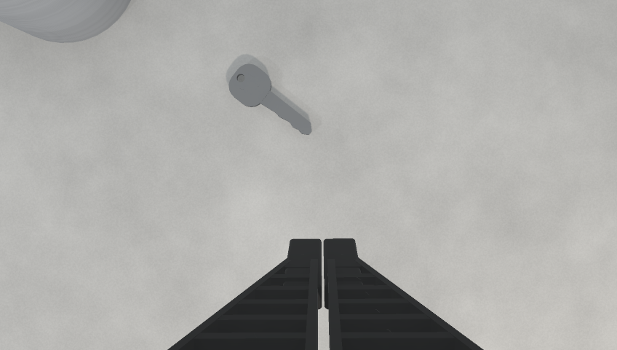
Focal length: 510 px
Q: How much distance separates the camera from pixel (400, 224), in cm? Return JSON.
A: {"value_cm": 25.4}
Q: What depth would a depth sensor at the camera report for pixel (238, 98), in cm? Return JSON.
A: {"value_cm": 24.8}
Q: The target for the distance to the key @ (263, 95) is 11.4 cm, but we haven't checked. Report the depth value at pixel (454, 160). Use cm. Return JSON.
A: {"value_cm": 25.3}
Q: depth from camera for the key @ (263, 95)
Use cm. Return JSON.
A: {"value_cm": 24.8}
